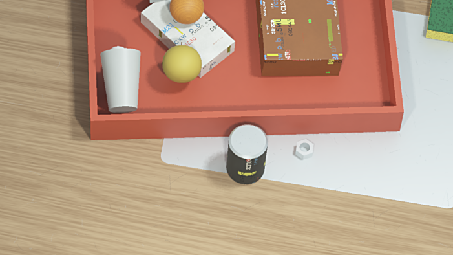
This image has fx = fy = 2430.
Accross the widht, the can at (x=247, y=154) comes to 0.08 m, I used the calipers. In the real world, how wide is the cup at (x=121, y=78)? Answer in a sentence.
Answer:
The cup at (x=121, y=78) measures 0.07 m across.
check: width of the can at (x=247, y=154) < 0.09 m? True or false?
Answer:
true
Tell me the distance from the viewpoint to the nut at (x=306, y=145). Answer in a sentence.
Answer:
The nut at (x=306, y=145) sits 5.23 m from the camera.
